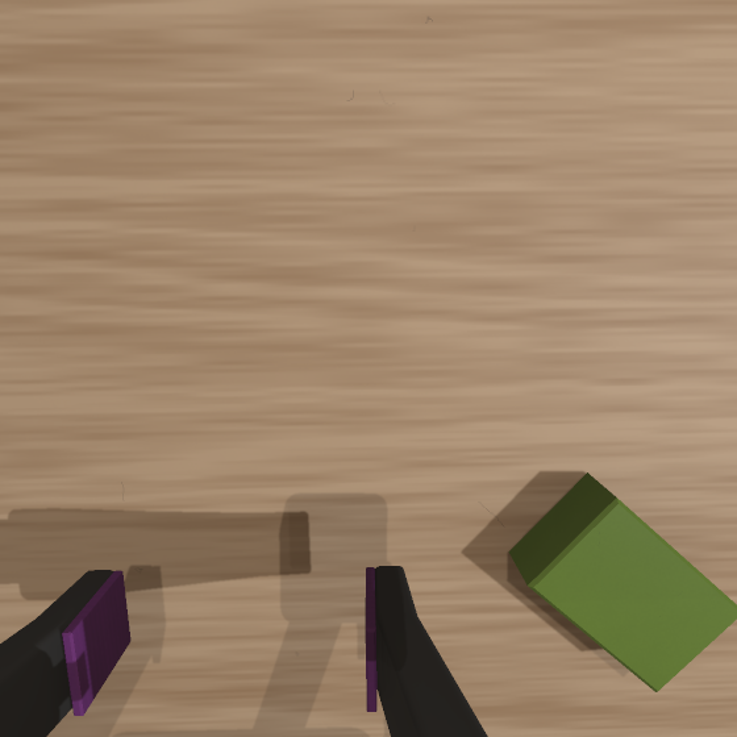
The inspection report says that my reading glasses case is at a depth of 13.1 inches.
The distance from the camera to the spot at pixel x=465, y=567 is 6.8 inches.
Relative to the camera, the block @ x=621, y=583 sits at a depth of 6 inches.
